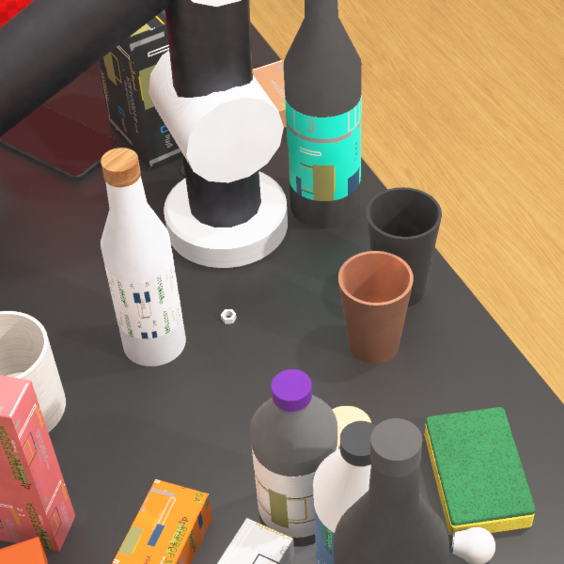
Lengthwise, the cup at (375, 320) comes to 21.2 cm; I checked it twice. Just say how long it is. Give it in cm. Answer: 21.2cm
